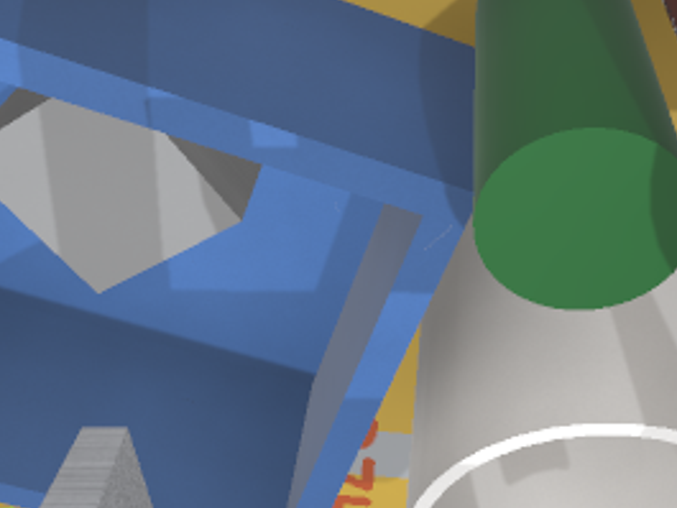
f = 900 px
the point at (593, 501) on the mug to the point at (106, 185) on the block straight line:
139 millimetres.
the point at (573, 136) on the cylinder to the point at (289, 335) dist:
144 millimetres.
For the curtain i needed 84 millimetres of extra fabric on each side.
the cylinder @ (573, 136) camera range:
119 millimetres.
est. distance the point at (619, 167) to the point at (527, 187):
13 millimetres.
